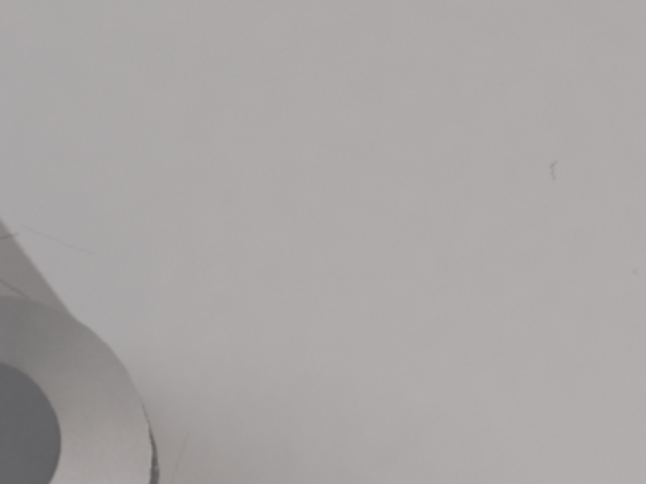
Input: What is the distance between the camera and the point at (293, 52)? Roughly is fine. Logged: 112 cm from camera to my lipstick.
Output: 105 cm
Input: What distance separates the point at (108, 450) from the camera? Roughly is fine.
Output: 93 cm
